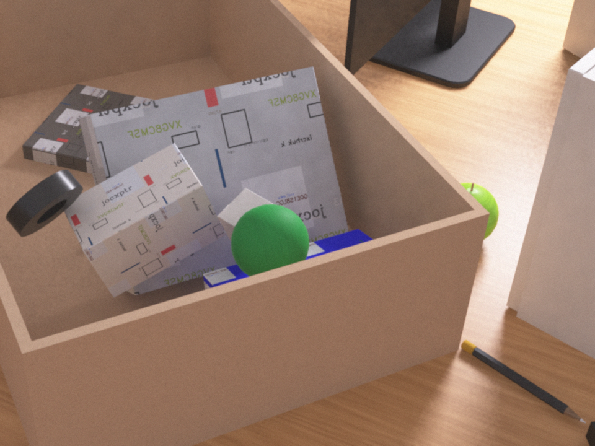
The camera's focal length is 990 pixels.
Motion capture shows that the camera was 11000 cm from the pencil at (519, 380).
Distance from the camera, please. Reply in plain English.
That 11000 cm doesn't fit this picture. I'd estimate 91.7 cm.
